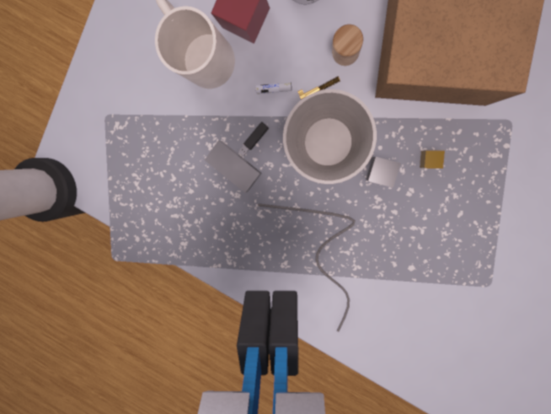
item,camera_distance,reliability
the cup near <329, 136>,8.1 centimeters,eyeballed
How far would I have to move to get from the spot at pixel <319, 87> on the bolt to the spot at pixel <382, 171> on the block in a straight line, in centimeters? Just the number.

12.6

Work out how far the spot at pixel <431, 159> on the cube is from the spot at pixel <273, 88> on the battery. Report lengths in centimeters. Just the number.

20.7

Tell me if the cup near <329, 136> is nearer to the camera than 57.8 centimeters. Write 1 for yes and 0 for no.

1

